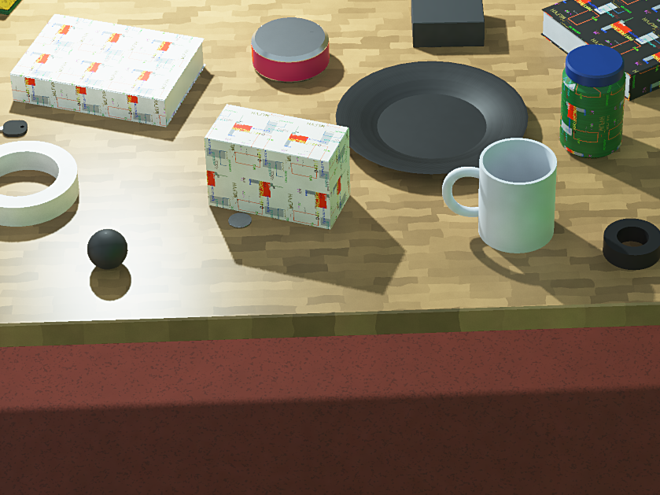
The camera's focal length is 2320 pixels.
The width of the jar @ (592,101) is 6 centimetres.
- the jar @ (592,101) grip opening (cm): 6
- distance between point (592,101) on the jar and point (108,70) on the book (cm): 48
